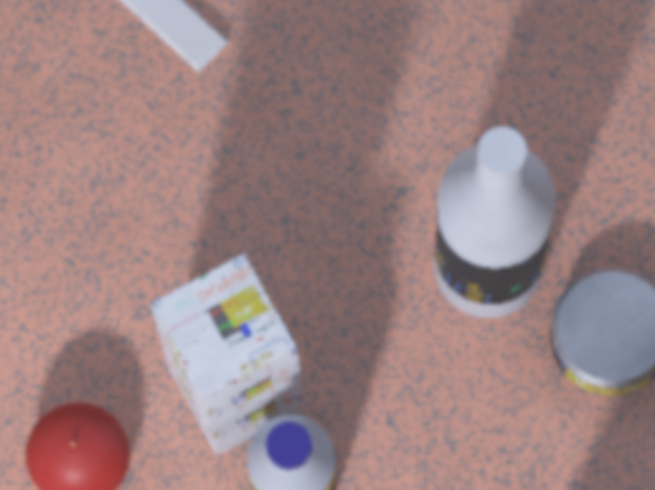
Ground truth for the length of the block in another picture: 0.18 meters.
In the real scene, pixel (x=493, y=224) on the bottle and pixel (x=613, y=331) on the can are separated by 0.2 meters, point to point.
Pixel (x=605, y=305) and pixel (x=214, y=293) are 0.31 meters apart.
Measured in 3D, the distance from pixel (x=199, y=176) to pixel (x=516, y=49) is 0.24 meters.
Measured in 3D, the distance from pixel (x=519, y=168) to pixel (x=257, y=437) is 0.28 meters.
